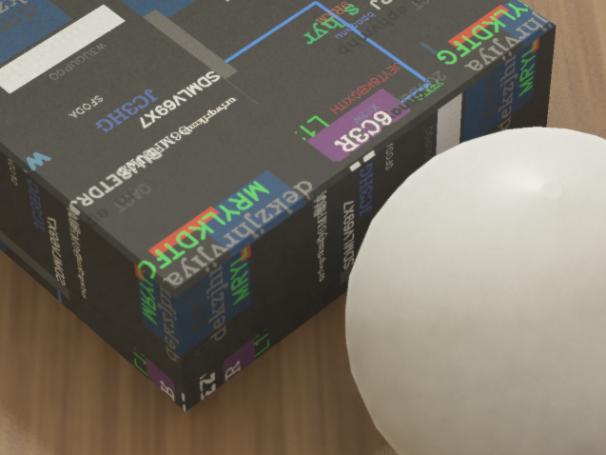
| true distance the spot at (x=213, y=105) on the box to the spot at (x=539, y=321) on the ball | 8 cm |
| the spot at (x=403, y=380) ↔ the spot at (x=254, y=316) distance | 5 cm |
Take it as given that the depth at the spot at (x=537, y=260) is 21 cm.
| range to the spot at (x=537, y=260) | 21 cm |
